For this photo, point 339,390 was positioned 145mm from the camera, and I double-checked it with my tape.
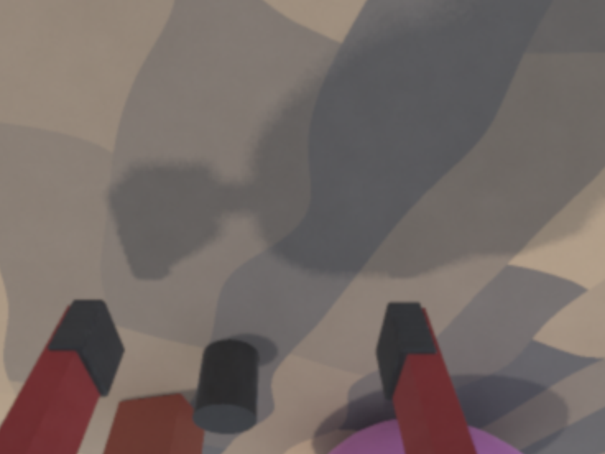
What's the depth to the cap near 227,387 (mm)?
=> About 110mm
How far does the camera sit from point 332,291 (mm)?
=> About 112mm
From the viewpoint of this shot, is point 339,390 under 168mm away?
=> Yes
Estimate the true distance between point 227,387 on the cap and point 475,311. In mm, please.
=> About 76mm
